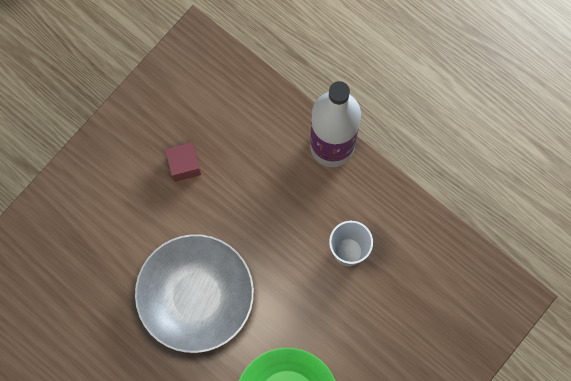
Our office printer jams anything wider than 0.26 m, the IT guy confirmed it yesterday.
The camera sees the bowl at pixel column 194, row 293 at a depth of 1.77 m.
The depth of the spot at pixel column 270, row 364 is 1.74 m.
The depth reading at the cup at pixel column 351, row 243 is 1.79 m.
